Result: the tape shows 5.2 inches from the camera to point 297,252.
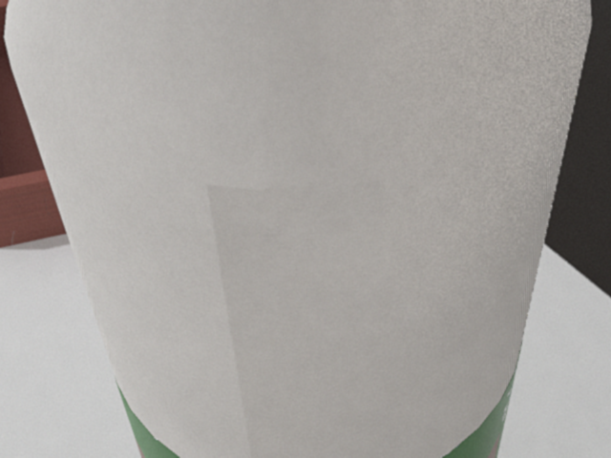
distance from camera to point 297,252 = 5.2 inches.
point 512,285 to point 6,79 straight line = 18.1 inches.
